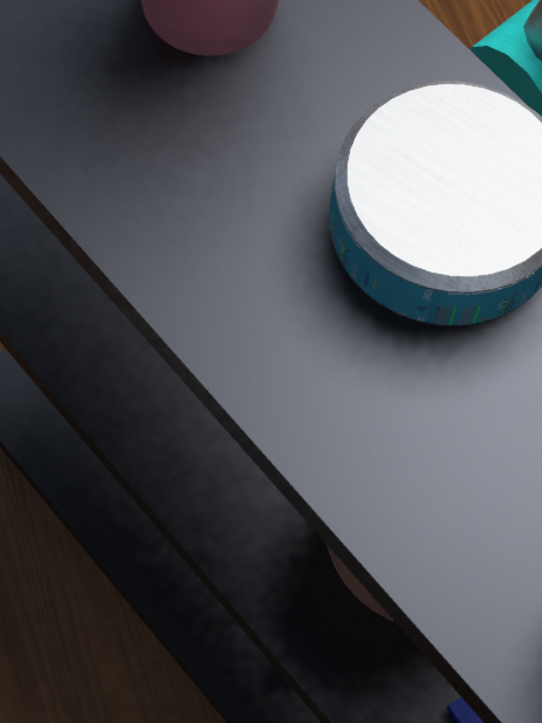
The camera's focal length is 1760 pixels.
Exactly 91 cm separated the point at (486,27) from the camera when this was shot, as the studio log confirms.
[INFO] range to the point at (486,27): 91 cm
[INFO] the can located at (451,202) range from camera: 46 cm
